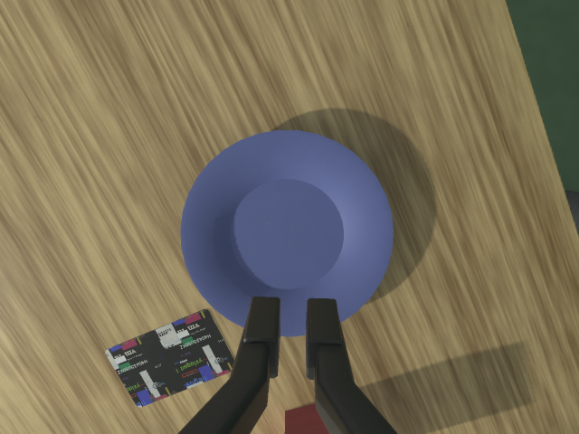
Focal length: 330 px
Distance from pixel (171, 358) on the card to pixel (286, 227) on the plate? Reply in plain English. Between pixel (286, 227) on the plate and pixel (171, 358) on the card, the distance is 13.4 cm.
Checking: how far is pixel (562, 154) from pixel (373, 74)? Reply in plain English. Going straight from pixel (562, 154) to pixel (373, 74) covers 29.8 cm.
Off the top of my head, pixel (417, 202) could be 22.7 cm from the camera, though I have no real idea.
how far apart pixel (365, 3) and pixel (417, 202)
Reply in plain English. The segment joining pixel (365, 3) and pixel (417, 202) has a length of 13.1 cm.
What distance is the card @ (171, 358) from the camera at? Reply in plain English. Seen from the camera, the card @ (171, 358) lies at a depth of 24.9 cm.
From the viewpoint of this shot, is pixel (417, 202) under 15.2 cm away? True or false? False.
